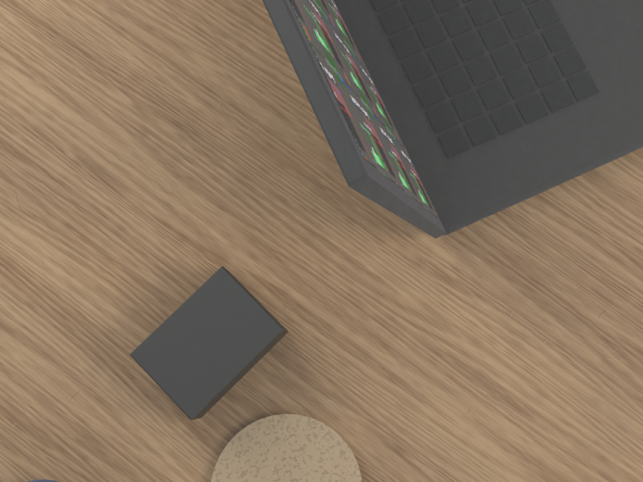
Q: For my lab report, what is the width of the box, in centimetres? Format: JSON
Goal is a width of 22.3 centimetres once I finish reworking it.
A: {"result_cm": 7.8}
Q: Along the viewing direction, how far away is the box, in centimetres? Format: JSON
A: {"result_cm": 43}
